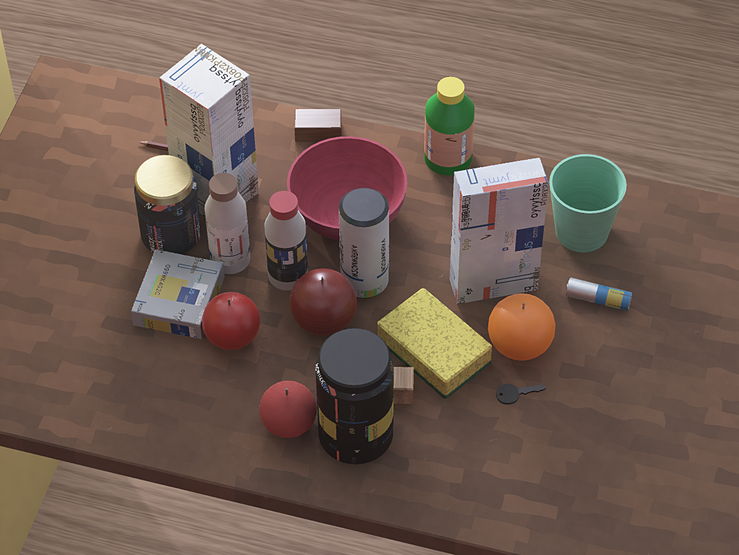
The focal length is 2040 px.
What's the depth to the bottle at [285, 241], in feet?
Around 7.2 feet

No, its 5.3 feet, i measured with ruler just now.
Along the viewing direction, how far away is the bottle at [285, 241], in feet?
5.3 feet

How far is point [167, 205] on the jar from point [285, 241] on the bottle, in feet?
Around 0.3 feet

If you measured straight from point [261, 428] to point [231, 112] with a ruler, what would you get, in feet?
Around 0.8 feet

